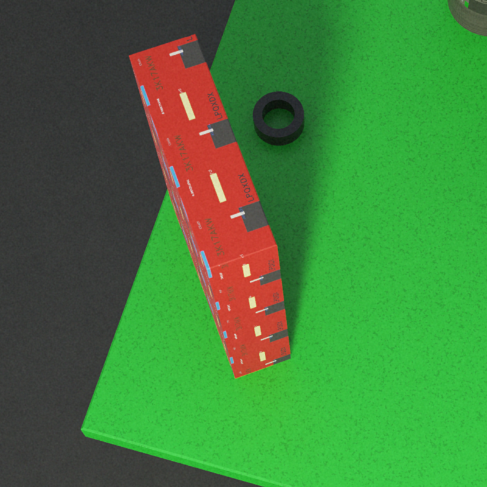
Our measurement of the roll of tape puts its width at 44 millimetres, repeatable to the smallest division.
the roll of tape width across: 44 millimetres
